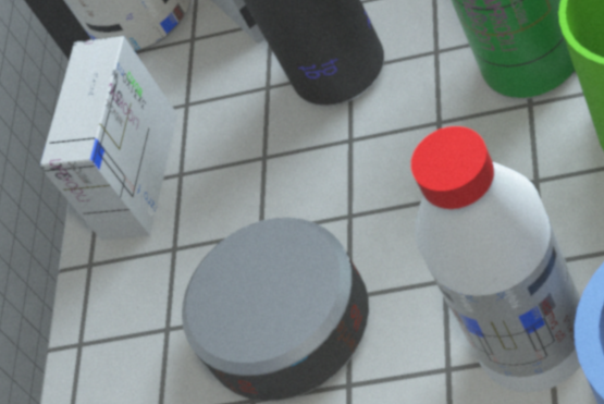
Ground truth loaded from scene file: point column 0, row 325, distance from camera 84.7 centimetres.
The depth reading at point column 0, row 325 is 84.7 centimetres.
